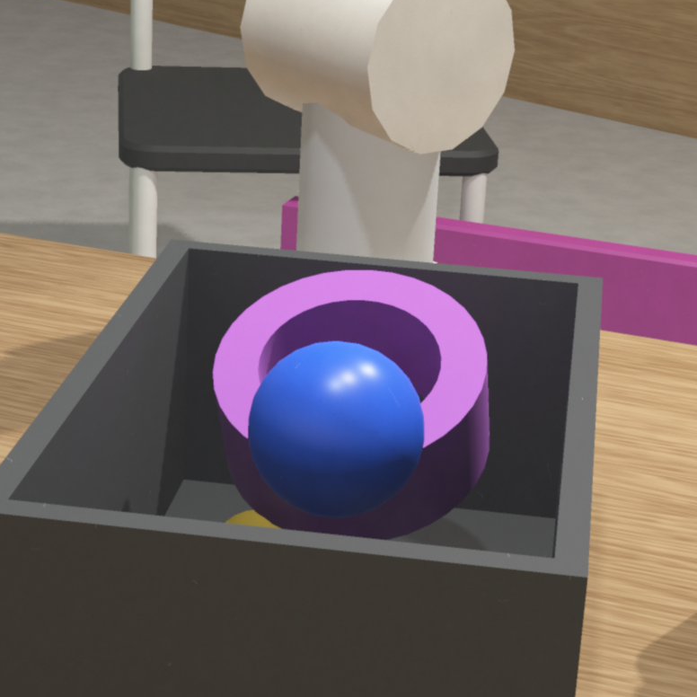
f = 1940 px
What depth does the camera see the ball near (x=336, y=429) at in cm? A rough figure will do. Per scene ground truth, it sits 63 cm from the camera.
63 cm

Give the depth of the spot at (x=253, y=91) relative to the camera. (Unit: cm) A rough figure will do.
221 cm

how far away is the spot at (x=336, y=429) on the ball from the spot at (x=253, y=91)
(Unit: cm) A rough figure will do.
161 cm

